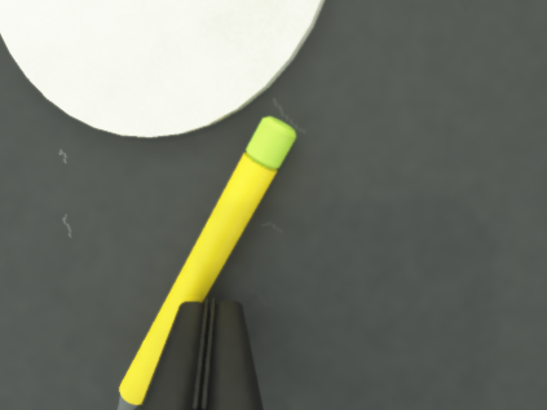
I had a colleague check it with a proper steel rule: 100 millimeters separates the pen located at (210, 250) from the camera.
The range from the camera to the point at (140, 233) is 113 millimeters.
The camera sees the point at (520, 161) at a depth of 90 millimeters.
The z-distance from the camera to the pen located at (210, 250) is 100 millimeters.
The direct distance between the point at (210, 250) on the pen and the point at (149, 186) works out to 25 millimeters.
